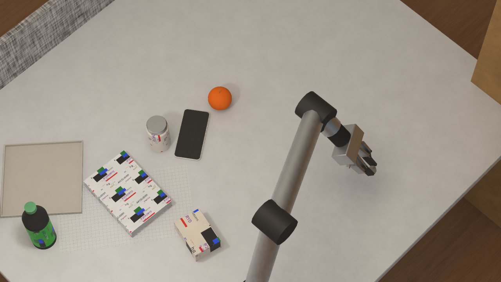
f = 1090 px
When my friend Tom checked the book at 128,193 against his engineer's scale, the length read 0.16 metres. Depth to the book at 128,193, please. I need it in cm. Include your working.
True size ≈ 16.0 cm (given)
Edge pixels: (103, 166), (153, 220)
Apparent size = √((153 − 103)² + (220 − 166)²) = 74 px
Distance = focal length × true size / apparent size = 1090 × 16.0 / 74 = 235.7 cm
